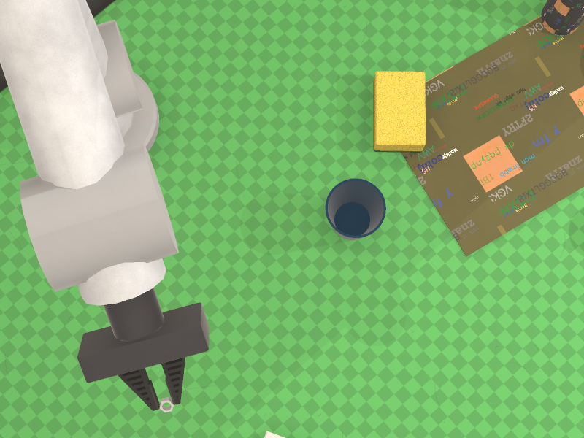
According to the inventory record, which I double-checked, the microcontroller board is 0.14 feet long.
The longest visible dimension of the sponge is 0.3 feet.
